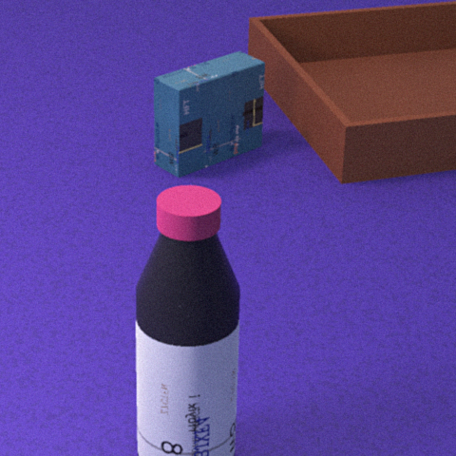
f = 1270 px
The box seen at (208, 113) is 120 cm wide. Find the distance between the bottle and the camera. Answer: 60 cm.
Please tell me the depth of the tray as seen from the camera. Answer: 113.9 cm.
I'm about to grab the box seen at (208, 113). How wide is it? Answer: About 9.2 cm, going by the photo. Is 120 cm a typo?
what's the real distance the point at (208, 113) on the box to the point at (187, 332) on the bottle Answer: 37.9 cm.
